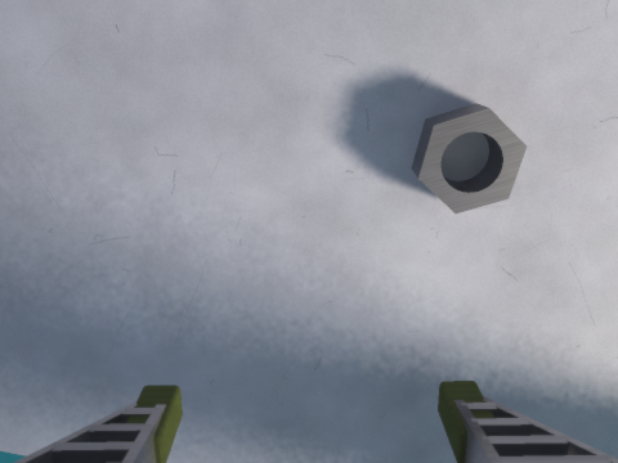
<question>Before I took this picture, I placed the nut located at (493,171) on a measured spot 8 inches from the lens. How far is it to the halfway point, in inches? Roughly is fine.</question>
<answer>4</answer>
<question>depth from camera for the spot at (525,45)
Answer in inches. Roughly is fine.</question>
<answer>8</answer>
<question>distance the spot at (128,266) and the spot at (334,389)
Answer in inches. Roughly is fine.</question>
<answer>4</answer>
